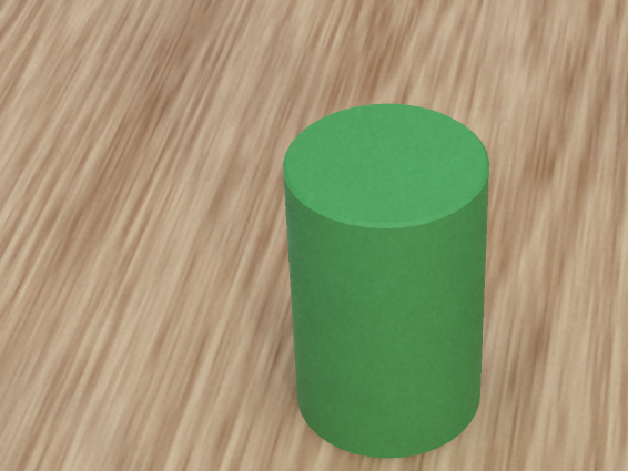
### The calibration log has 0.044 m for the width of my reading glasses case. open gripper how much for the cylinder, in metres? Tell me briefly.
I'd say 0.054 m.

